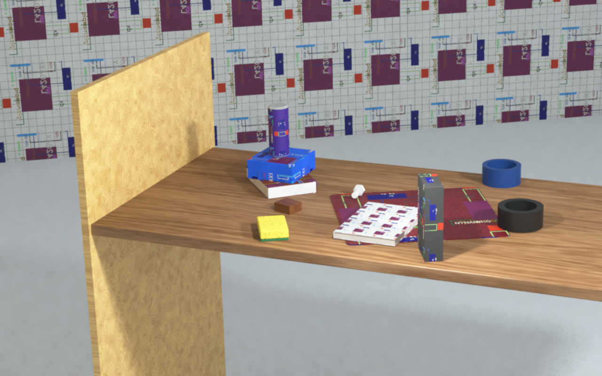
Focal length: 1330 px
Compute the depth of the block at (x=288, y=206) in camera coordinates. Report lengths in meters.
3.24
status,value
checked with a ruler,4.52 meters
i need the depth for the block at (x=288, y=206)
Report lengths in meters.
4.52
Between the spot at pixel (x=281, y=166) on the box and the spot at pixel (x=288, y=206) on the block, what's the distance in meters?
0.23
